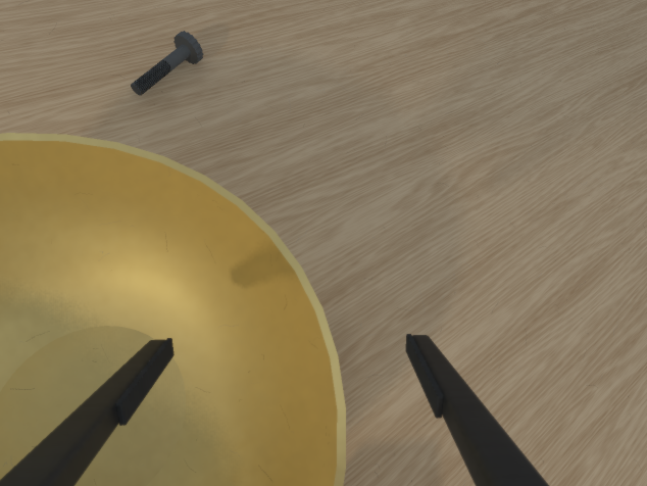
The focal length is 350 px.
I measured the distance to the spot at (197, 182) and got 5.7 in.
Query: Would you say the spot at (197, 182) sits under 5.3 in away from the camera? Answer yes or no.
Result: No
